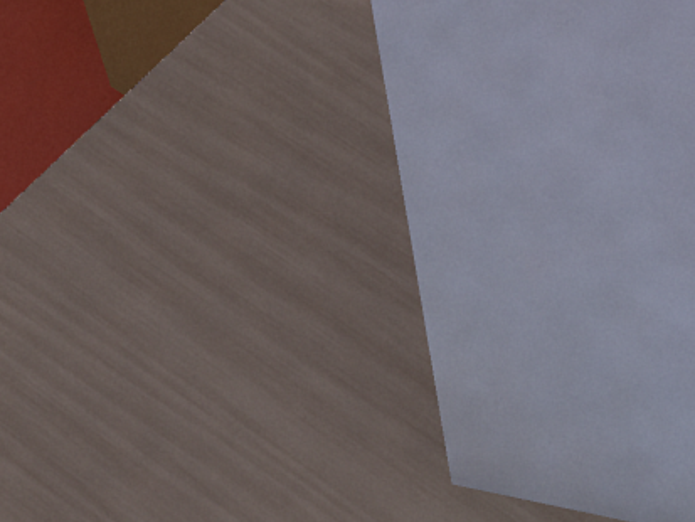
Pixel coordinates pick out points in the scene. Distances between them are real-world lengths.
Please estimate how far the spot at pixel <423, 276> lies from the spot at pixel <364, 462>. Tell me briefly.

Straight line: 0.24 m.

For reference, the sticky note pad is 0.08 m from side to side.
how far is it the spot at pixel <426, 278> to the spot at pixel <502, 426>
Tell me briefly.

Roughly 0.15 m.

